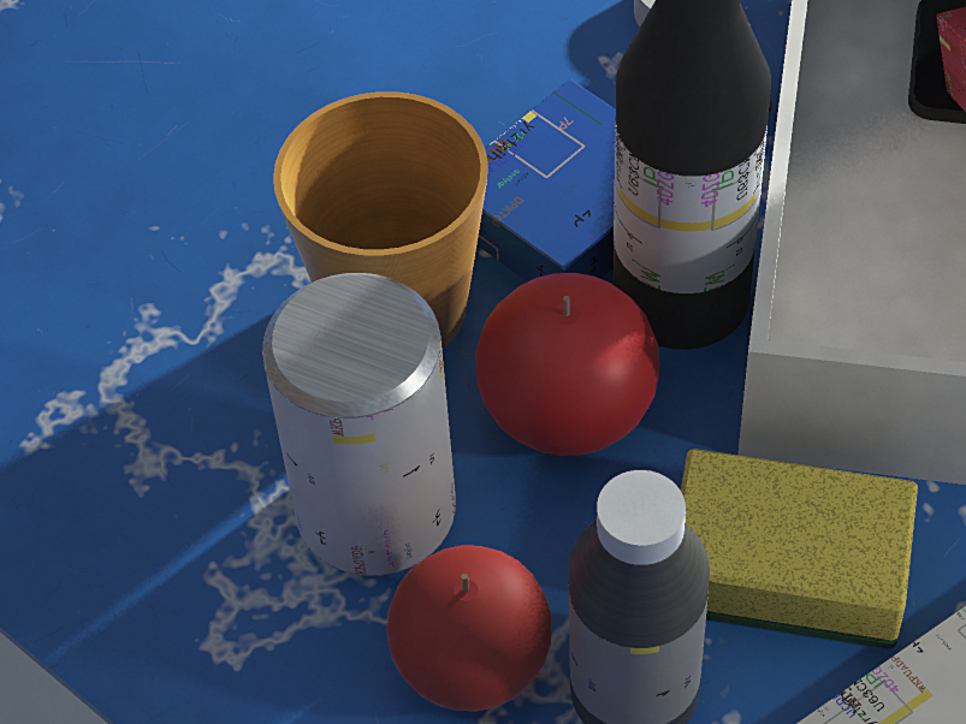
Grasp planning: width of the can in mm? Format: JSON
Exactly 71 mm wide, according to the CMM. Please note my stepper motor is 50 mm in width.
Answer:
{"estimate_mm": 71}
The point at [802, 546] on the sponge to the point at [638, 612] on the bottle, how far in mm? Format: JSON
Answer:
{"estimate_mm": 127}
